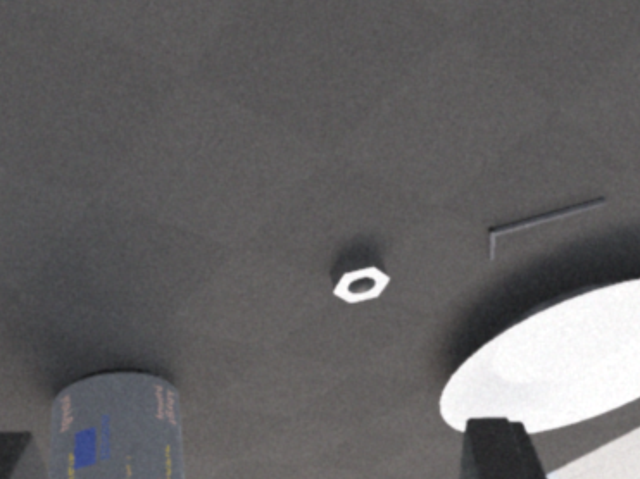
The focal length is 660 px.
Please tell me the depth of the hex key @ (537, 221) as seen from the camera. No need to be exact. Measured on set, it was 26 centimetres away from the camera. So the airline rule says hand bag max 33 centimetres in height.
26 centimetres
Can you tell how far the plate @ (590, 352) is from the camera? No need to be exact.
approximately 37 centimetres
